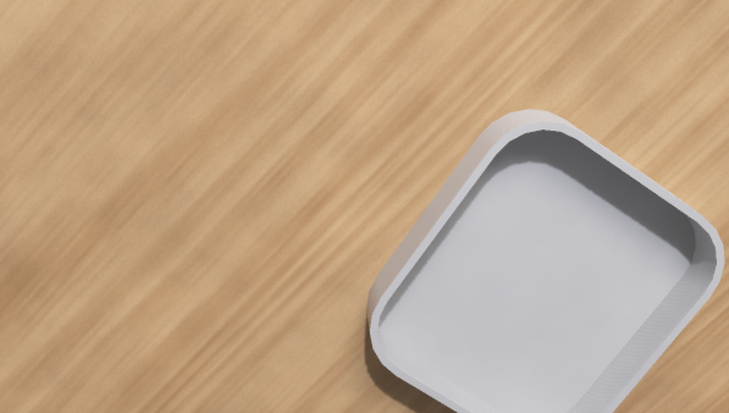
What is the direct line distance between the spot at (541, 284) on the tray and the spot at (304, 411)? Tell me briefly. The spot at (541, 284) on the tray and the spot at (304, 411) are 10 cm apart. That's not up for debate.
No need to estimate: it's 10 cm.
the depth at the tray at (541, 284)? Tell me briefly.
It's 31.7 cm away.
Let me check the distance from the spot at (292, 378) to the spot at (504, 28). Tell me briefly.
14.7 cm
